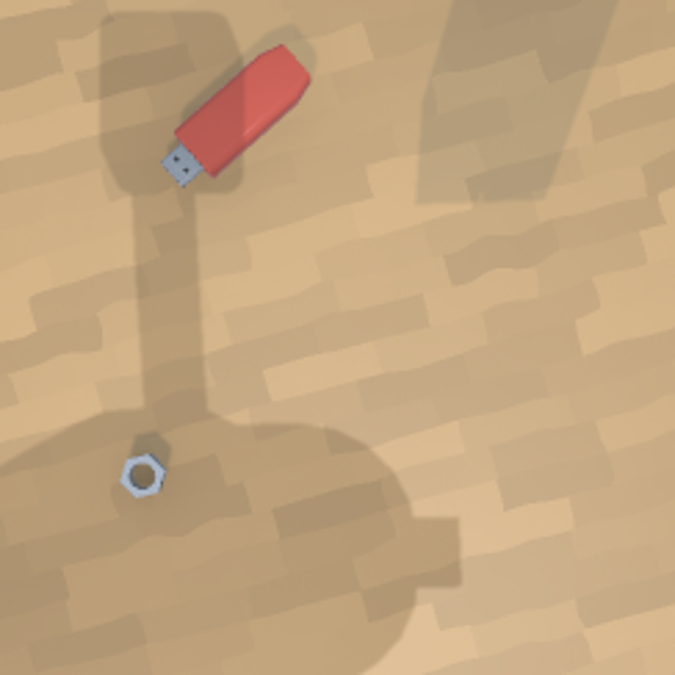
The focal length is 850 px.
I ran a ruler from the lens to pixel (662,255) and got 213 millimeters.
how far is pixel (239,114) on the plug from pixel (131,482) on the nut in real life Straight line: 91 millimeters.
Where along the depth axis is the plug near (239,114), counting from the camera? 204 millimeters from the camera.
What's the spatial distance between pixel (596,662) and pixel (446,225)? Straight line: 114 millimeters.
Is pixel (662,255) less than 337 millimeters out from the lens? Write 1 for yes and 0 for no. 1
